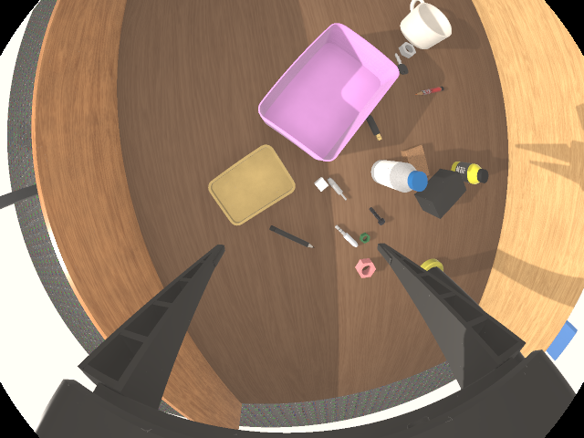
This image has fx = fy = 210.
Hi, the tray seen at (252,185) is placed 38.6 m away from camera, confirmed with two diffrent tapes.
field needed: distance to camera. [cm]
Roughly 38.6 cm. The 38.6 m figure must have the wrong number or unit.
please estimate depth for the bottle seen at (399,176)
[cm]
It's about 28.7 cm away.
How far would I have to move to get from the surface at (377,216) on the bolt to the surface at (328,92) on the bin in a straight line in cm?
That's roughly 26.4 cm.
